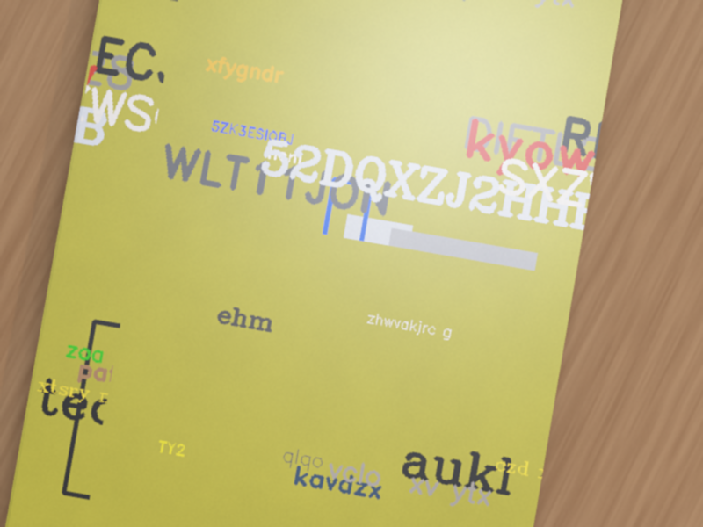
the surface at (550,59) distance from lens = 46.8 cm
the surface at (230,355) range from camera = 46.5 cm
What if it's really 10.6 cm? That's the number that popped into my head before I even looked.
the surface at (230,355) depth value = 46.5 cm
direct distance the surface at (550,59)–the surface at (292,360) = 12.6 cm
